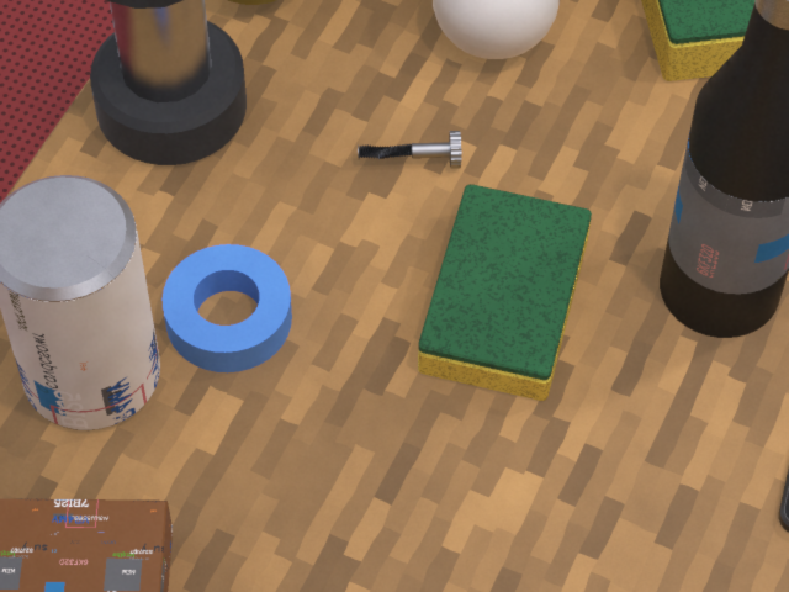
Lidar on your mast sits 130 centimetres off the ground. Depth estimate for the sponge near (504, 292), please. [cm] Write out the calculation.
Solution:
True span ≈ 6.5 cm
Opposite edges: (439, 275), (569, 307)
Apparent span = √((569 − 439)² + (307 − 275)²) = 134 px
Focal length ≈ 2070 px
Distance from the camera = focal length × true span / apparent span = 2070 × 6.5 / 134 = 100.4 cm
